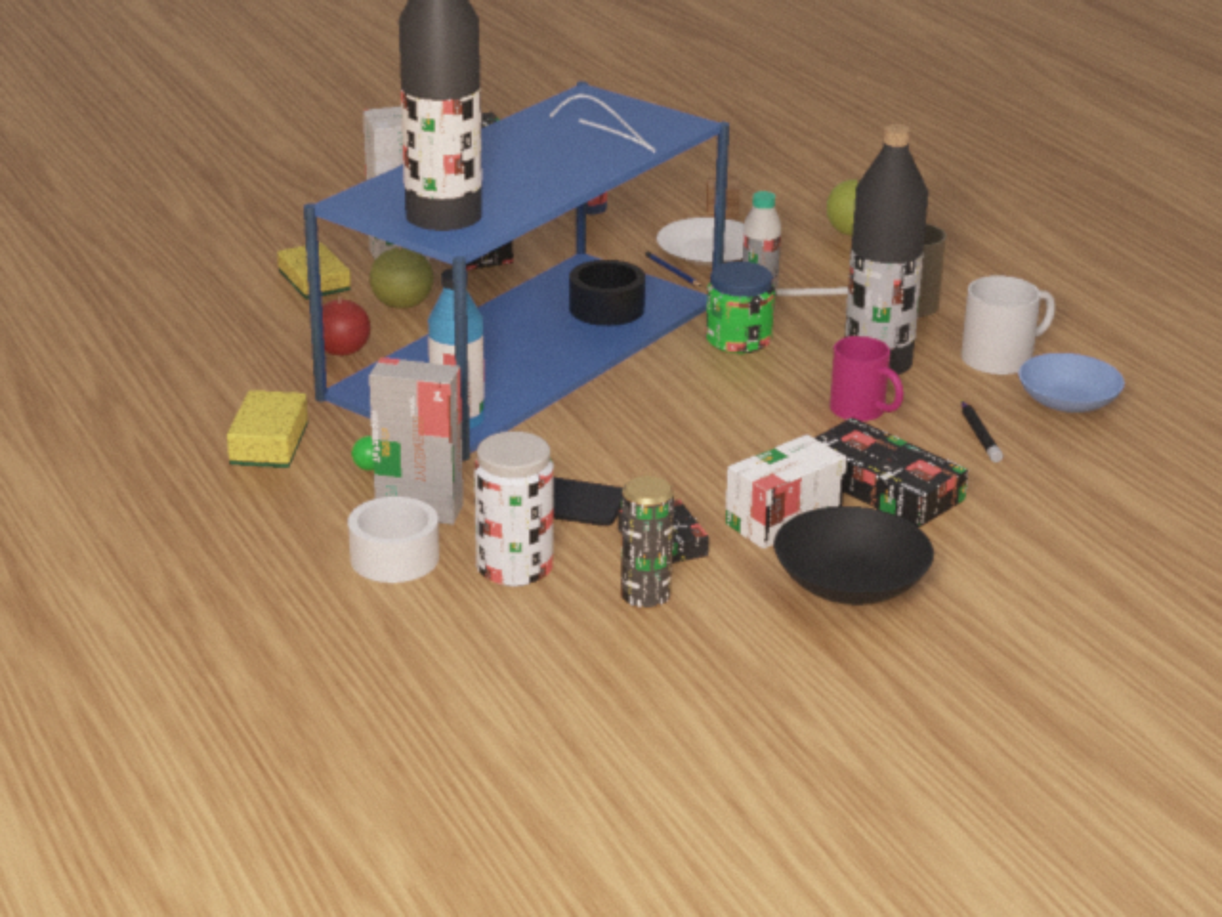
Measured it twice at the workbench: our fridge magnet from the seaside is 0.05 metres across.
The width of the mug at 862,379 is 0.08 metres.
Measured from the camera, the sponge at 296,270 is 2.89 metres away.
